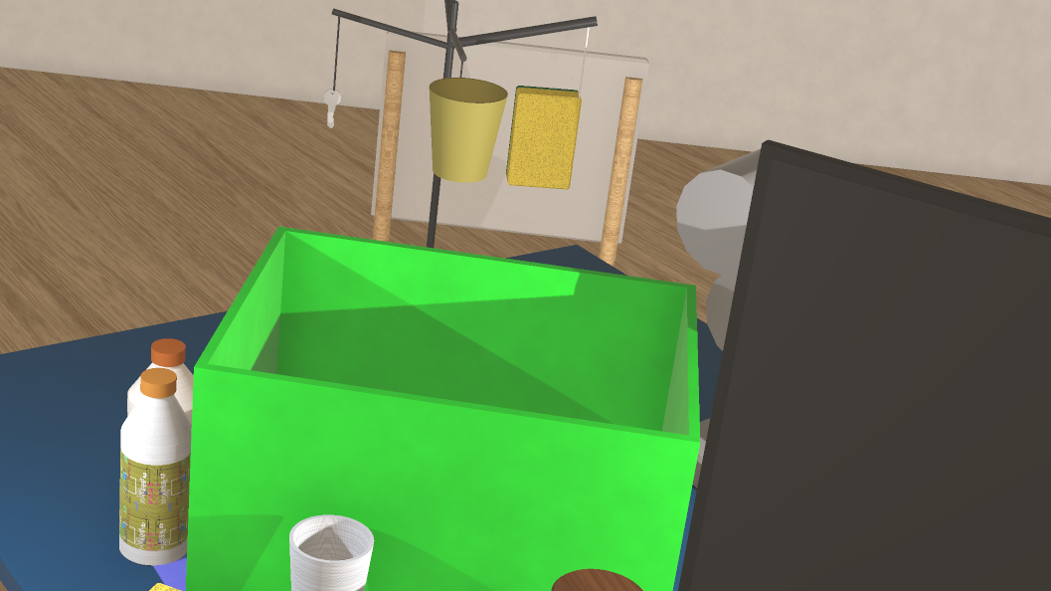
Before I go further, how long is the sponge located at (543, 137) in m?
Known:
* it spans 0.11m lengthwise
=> 0.11m
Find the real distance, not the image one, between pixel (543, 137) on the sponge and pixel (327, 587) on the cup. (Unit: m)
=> 0.71m
